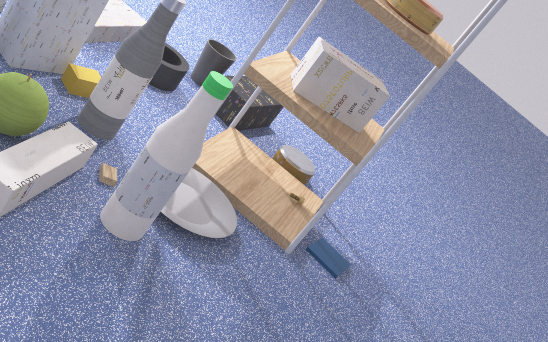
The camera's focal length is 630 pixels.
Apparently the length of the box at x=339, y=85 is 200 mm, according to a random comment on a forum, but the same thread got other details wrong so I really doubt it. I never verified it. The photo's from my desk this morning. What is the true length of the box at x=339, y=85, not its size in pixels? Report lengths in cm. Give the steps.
Depth ≈ 98.6 cm
Endpoints: (301, 60), (376, 112)
Size in the image = √((376 − 301)² + (112 − 60)²) = 91 px
True size = depth × size in the image / focal length = 98.6 × 91 / 630 = 14.2 cm
